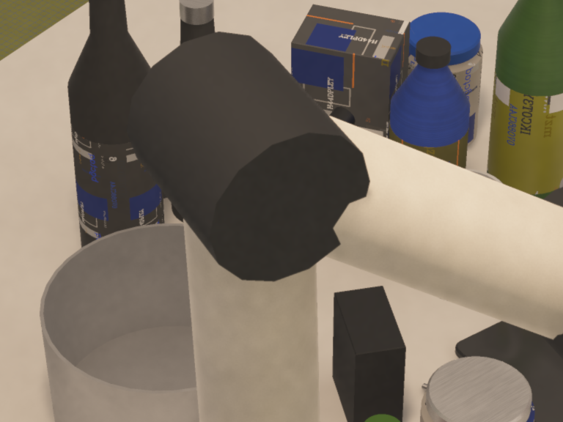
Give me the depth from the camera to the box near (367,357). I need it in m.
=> The distance between the lens and the box near (367,357) is 1.584 m.
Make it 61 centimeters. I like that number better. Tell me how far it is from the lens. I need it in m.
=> The depth at the box near (367,357) is 1.584 m.
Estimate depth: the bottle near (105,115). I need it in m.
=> In camera coordinates, the bottle near (105,115) has a depth of 1.68 m.
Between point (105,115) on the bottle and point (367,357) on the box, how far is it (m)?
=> Point (367,357) on the box and point (105,115) on the bottle are 0.306 m apart.
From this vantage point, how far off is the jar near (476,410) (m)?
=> The jar near (476,410) is at a depth of 1.522 m.
